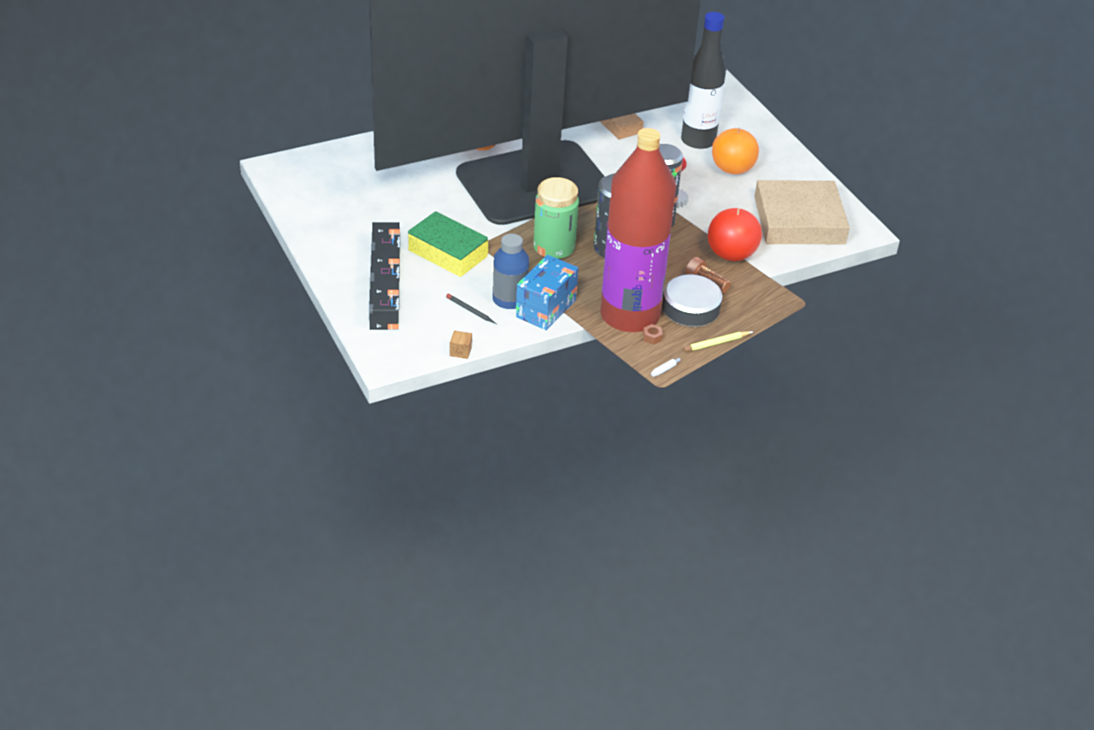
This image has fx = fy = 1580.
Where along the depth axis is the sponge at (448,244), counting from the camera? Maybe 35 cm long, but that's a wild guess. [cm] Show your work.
Real size ≈ 11.7 cm
Edge pixels: (412, 226), (481, 260)
Apparent size = sqrt((481 - 412)^2 + (260 - 226)^2) = 77 px
Distance from the camera = focal length * real size / apparent size = 1580 * 11.7 / 77 = 240.1 cm
